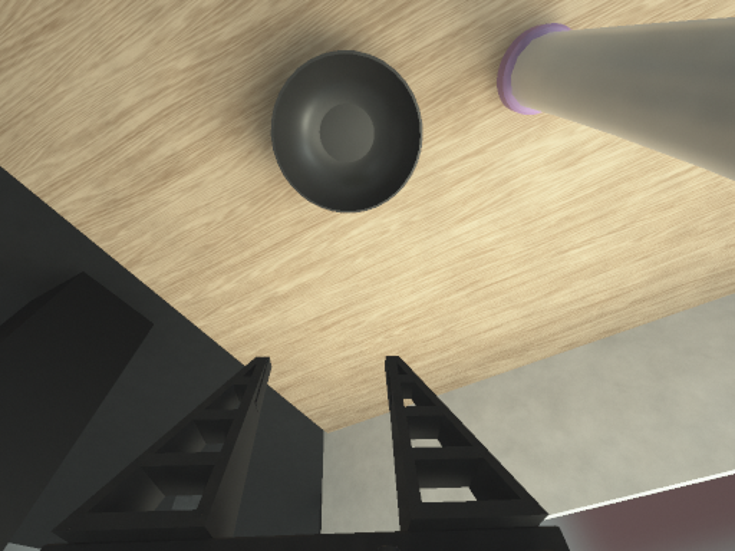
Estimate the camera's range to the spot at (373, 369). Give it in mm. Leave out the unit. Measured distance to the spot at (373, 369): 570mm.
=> 570
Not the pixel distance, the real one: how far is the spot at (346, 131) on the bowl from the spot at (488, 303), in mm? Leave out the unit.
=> 342
